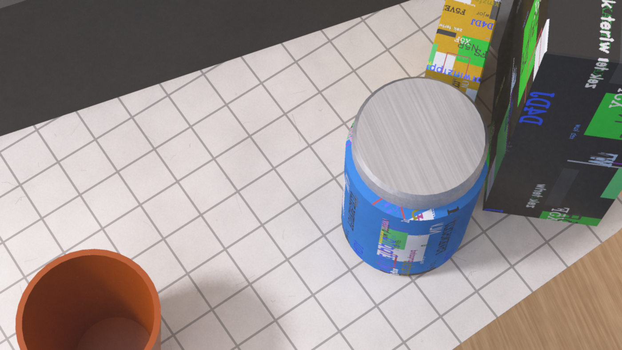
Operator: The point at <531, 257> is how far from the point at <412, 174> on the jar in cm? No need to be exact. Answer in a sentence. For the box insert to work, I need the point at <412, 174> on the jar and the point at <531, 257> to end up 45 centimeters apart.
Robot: A string stretched from the point at <412, 174> on the jar to the point at <531, 257> would measure 13 centimeters.
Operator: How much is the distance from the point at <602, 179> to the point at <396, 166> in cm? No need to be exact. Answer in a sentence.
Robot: In the real scene, the point at <602, 179> and the point at <396, 166> are separated by 12 centimeters, point to point.
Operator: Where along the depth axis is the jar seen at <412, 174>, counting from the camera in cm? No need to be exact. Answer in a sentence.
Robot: The jar seen at <412, 174> has a depth from the camera of 50 centimeters.
